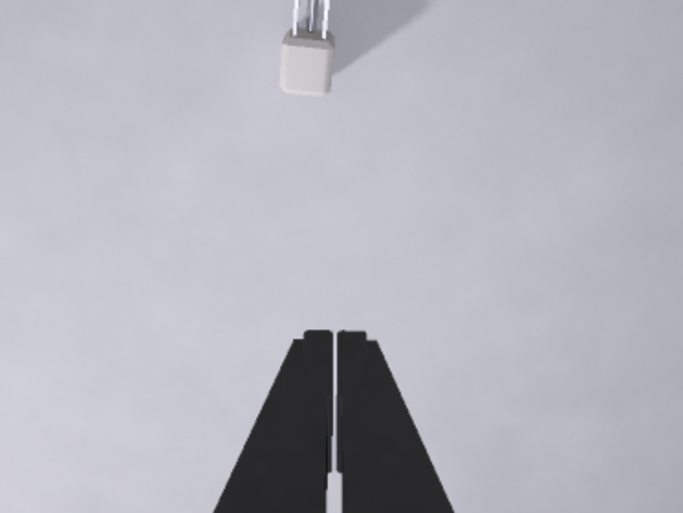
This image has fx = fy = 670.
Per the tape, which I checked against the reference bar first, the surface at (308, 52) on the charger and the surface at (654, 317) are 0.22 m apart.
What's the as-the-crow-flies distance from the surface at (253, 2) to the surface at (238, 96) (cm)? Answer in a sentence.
Measured point to point, the surface at (253, 2) and the surface at (238, 96) are 3.9 cm apart.
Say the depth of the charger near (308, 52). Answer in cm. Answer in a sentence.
The distance from the camera to the charger near (308, 52) is 25.4 cm.
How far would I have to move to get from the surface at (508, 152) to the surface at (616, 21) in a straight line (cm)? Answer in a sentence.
The 3D distance between the surface at (508, 152) and the surface at (616, 21) comes to 6.6 cm.
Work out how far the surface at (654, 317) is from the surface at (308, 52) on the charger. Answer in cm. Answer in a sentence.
The 3D distance between the surface at (308, 52) on the charger and the surface at (654, 317) comes to 22 cm.
